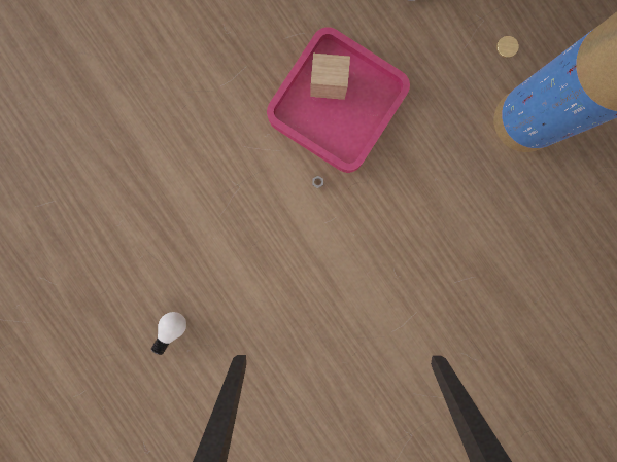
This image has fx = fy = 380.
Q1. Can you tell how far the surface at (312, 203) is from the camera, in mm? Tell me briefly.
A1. I'd estimate 346 mm.

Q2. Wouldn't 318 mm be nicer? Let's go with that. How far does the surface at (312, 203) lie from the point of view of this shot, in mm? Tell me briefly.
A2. 346 mm.

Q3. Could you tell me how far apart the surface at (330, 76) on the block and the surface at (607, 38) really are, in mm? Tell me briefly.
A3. 187 mm or so.

